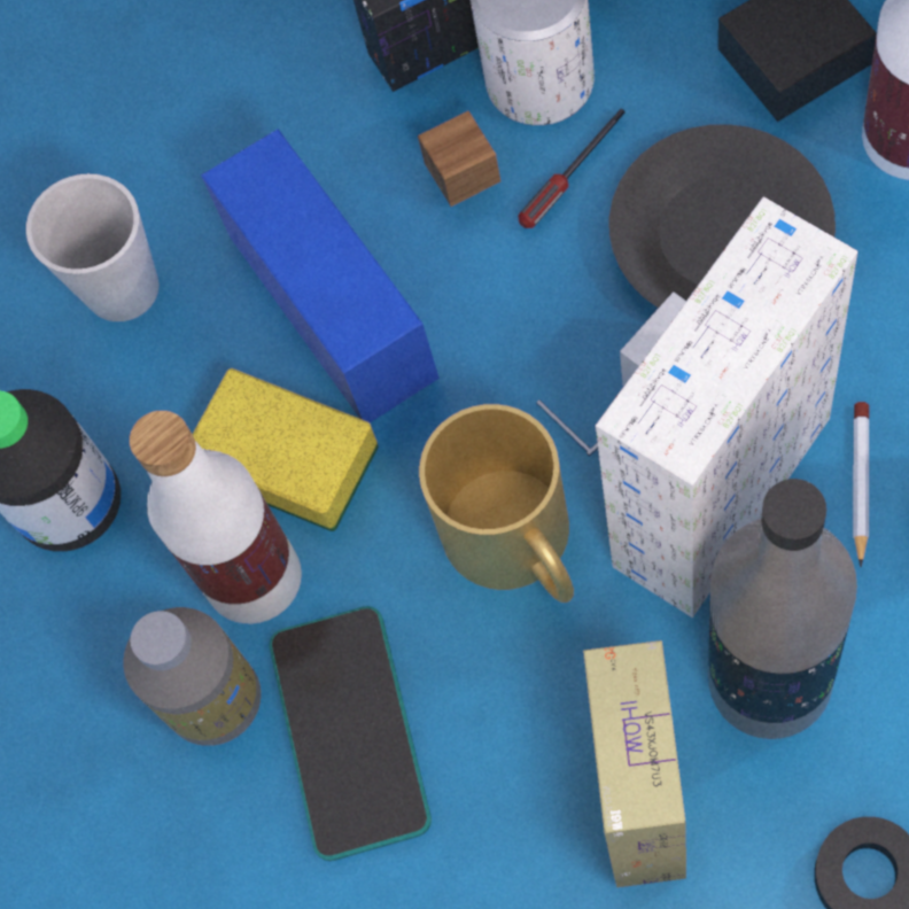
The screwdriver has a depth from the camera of 1.31 metres.
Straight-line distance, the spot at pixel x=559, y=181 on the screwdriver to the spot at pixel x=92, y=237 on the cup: 0.3 metres.
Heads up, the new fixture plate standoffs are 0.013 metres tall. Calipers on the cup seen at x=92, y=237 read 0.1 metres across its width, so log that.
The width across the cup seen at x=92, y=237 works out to 0.1 metres.
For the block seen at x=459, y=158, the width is 0.04 metres.
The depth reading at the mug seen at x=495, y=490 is 1.29 metres.
